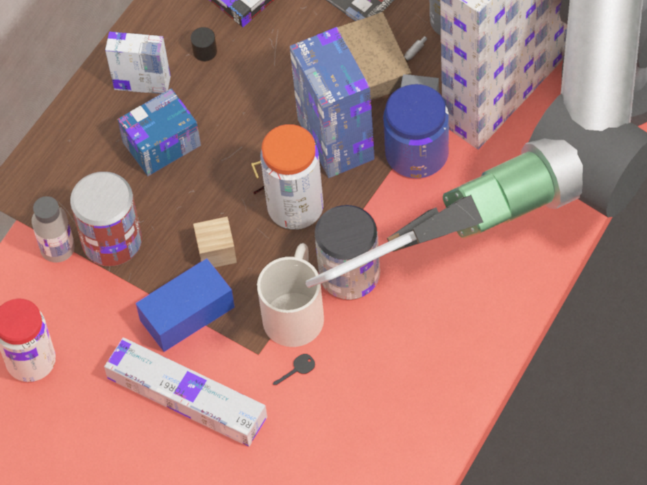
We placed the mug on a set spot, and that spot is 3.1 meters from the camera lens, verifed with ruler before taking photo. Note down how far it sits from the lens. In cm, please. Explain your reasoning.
Depth ≈ 310.0 cm (from the question)
So the depth is 310.0 cm.
